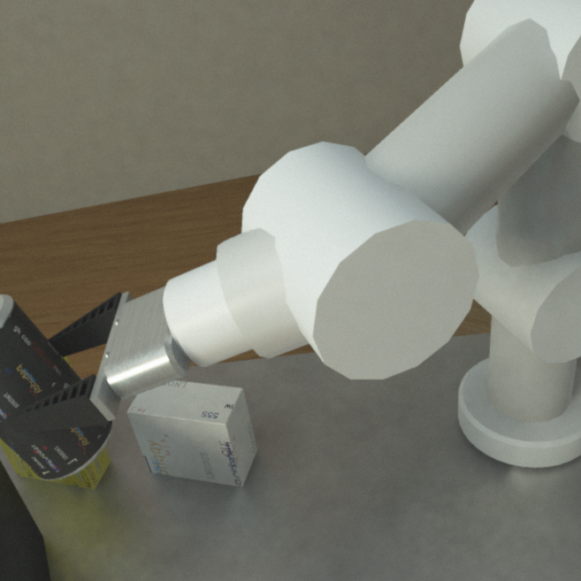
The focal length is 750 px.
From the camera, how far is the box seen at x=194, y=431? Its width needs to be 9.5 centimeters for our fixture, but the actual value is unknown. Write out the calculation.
Physical size ≈ 12.4 cm
Edges: (129, 419), (254, 439)
Size in the image = √((254 - 129)² + (439 - 419)²) = 127 px
Distance from the camera = focal length · physical size / size in the image = 750 · 12.4 / 127 = 73.2 cm
